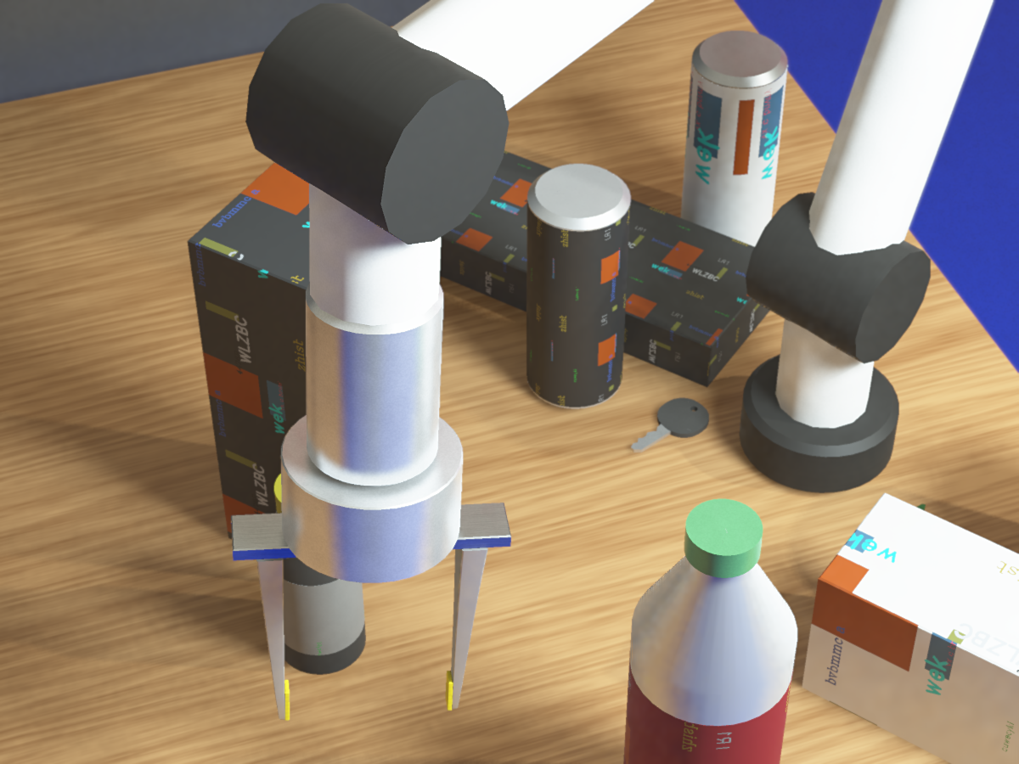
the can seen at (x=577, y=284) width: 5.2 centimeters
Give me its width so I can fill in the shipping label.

5.2 centimeters.

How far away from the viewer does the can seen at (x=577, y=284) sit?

109.5 centimeters.

